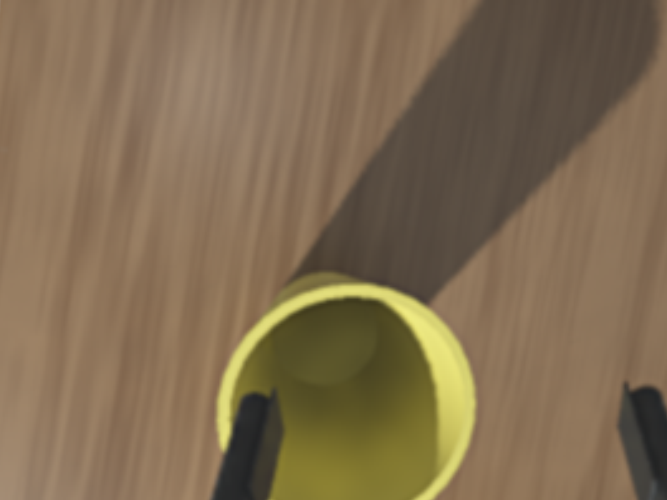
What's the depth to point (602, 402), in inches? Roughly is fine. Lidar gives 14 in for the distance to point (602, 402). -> 14
